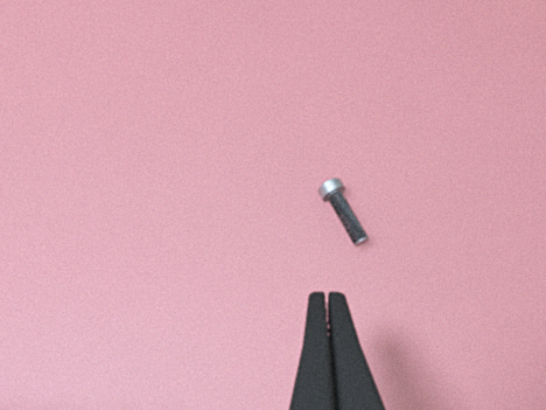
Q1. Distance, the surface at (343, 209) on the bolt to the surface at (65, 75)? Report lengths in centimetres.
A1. 12.1 cm

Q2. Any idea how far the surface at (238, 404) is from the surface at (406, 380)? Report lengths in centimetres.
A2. 5.3 cm

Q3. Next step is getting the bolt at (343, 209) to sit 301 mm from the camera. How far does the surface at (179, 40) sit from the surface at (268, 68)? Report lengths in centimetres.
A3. 3.9 cm

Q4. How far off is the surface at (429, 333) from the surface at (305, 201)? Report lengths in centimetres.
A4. 6.2 cm

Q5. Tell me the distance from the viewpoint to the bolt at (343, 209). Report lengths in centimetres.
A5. 18.5 cm

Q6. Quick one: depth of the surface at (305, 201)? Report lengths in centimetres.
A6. 19.5 cm

